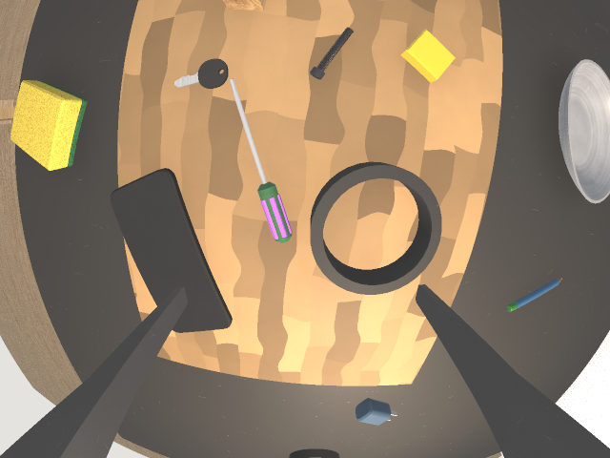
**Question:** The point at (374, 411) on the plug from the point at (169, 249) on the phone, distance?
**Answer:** 10.9 in

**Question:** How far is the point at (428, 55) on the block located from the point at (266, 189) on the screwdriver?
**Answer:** It's about 5.7 in.

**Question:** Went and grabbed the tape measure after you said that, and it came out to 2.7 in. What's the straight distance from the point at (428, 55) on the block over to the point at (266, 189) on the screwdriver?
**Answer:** Straight line: 2.7 in.

